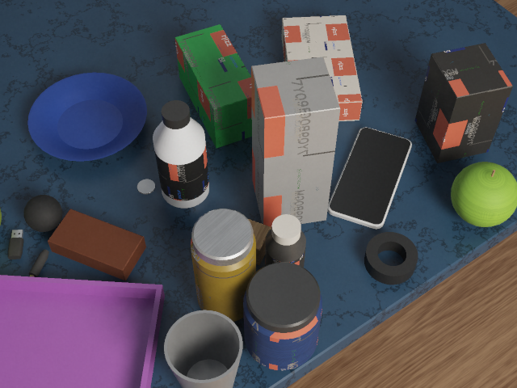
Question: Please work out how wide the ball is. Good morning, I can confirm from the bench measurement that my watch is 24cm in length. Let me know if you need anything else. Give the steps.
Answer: Distance from the camera ≈ 87.3 cm
Edge pixels: (23, 213), (61, 213)
Size in the image = 61 - 23 = 38 px
Focal length ≈ 770 px
Actual size = distance from the camera × size in the image / focal length = 87.3 × 38 / 770 = 4.3 cm
